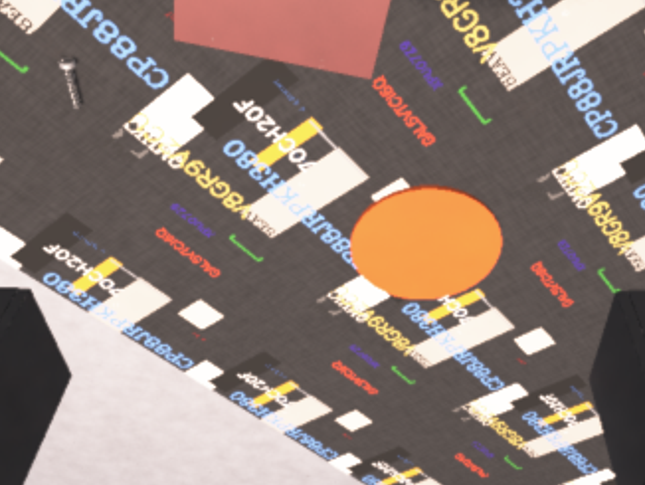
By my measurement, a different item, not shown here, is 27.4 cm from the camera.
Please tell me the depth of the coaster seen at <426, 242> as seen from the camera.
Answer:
43.1 cm.
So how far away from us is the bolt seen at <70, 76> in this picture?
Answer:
36.4 cm.
